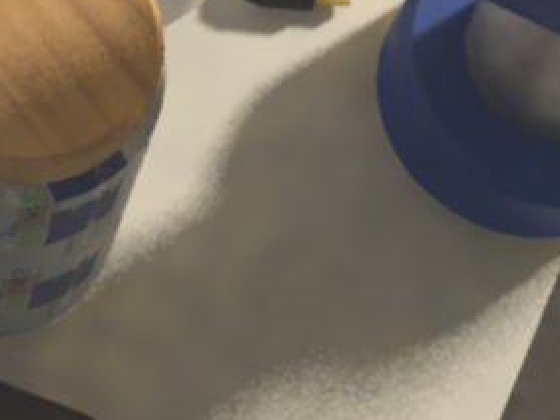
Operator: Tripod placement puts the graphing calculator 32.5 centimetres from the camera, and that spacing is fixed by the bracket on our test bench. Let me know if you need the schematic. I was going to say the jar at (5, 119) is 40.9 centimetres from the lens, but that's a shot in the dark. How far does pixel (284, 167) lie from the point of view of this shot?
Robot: 63.8 centimetres.
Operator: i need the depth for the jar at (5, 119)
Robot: 48.6 centimetres.
